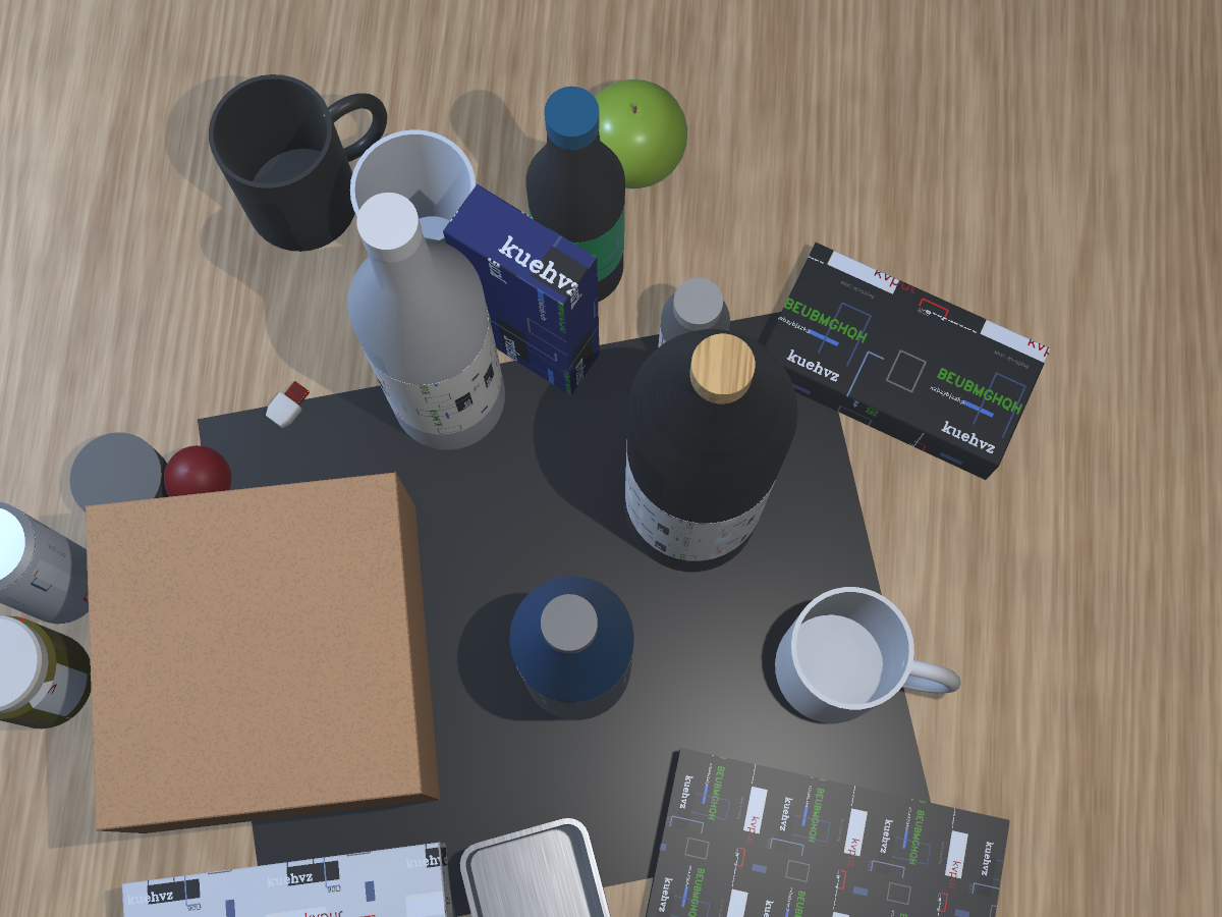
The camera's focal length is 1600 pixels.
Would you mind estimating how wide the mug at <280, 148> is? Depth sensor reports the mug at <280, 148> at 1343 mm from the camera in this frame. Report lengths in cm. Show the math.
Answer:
Depth = 134.3 cm, as given
Edge pixels: (210, 146), (351, 177)
Span in the image = √((351 − 210)² + (177 − 146)²) = 144 px
True span = depth × span in the image / focal length = 134.3 × 144 / 1600 = 12.1 cm
